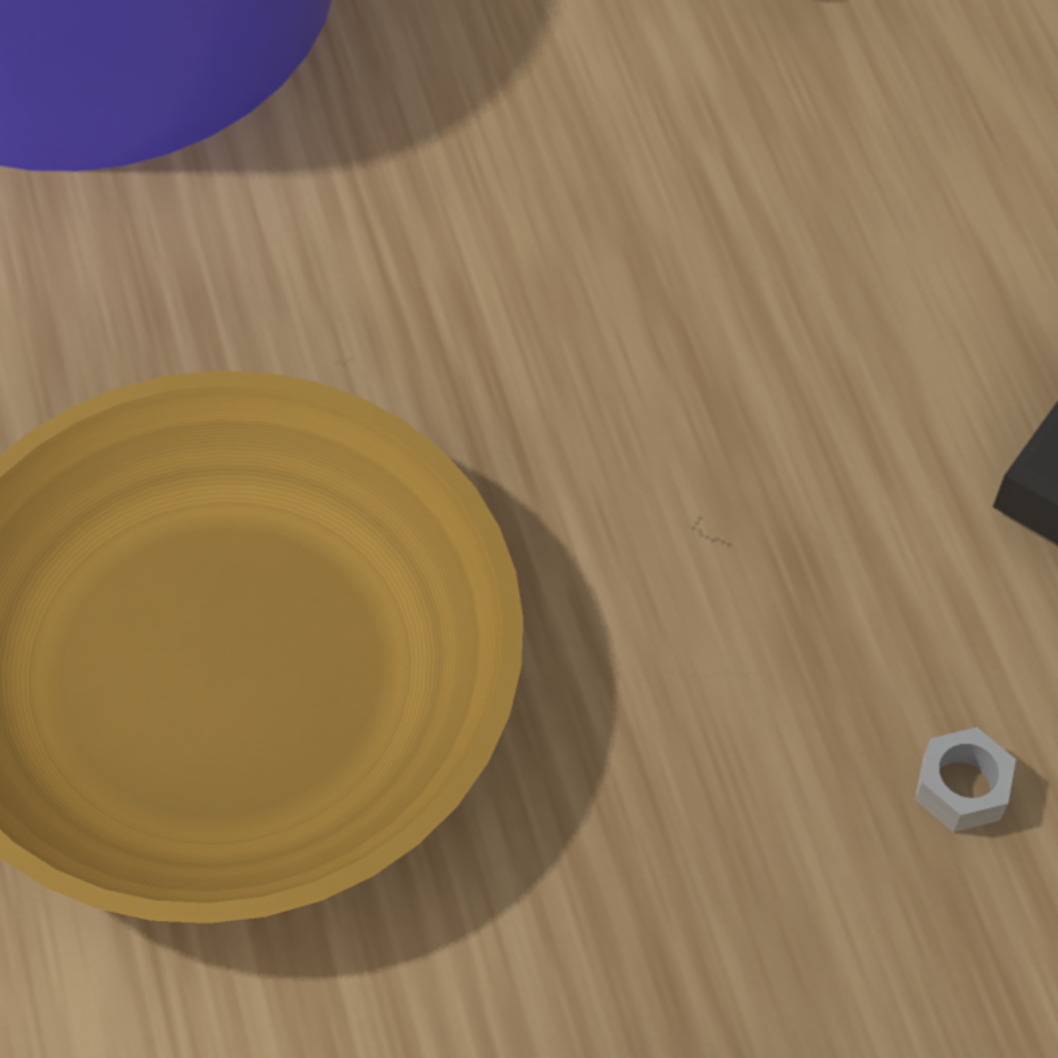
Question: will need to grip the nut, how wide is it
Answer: 0.5 in.

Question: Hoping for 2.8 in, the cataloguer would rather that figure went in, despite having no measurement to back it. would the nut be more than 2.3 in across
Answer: No.

